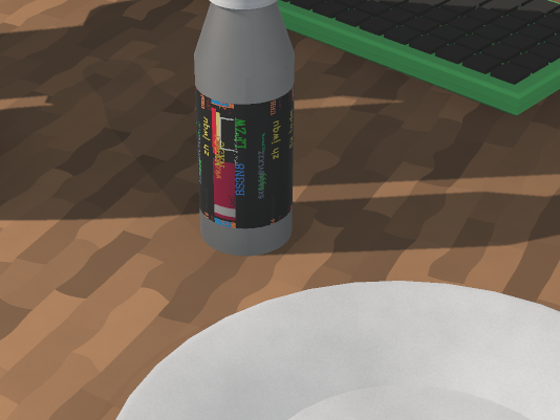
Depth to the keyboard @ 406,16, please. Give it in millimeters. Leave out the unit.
708
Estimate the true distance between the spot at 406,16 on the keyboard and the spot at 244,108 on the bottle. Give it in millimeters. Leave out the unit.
258
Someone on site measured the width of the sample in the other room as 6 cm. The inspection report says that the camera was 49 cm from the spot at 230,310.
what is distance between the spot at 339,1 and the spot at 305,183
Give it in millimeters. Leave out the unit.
198
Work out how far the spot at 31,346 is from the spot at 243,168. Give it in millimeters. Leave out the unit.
117
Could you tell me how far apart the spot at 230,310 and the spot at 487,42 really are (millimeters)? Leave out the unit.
278
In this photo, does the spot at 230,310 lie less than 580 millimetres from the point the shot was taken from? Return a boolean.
True
